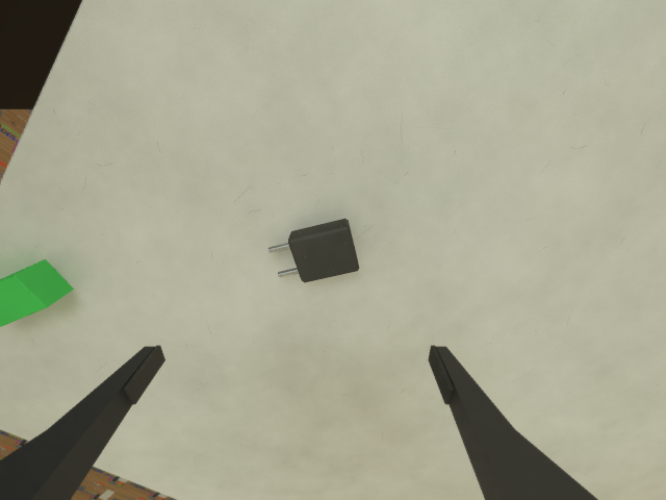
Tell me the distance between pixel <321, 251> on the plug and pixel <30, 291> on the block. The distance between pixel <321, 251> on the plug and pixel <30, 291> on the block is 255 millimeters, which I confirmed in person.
255 millimeters
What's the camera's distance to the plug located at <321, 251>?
248 millimeters
